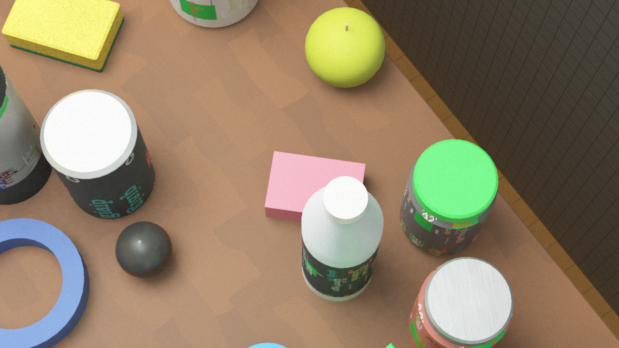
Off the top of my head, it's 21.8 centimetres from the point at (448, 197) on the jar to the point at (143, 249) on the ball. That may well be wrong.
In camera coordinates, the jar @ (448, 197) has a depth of 77.3 centimetres.
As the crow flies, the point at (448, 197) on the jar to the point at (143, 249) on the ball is 24.4 centimetres.
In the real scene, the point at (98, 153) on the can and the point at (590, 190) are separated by 94.5 centimetres, point to point.
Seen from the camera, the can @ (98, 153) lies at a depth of 77.6 centimetres.
